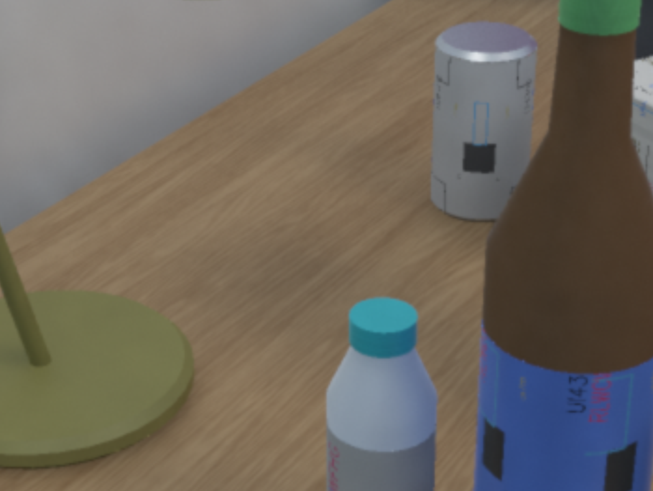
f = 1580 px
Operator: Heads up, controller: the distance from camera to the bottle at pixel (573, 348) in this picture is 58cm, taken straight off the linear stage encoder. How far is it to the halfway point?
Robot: 29cm
